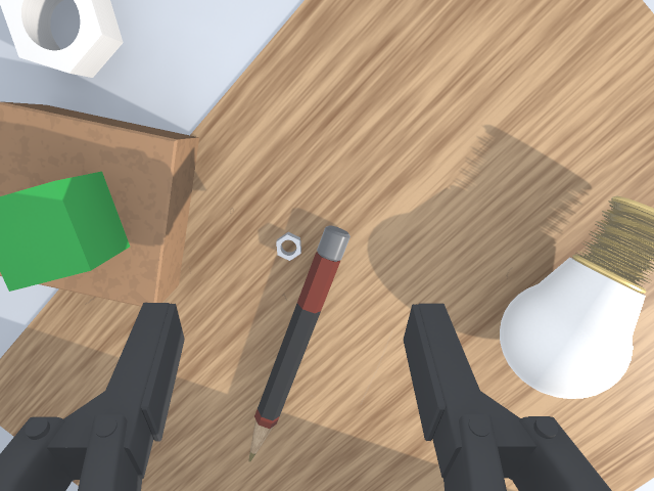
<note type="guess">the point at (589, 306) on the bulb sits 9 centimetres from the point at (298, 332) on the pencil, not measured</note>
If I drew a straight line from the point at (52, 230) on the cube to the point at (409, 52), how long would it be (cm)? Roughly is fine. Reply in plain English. Measured in 3D, the distance from the point at (52, 230) on the cube to the point at (409, 52) is 14 centimetres.
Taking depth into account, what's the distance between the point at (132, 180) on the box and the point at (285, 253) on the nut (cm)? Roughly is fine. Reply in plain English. The straight-line distance between the point at (132, 180) on the box and the point at (285, 253) on the nut is 7 centimetres.
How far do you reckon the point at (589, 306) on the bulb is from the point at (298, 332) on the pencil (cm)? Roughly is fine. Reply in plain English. A string stretched from the point at (589, 306) on the bulb to the point at (298, 332) on the pencil would measure 11 centimetres.
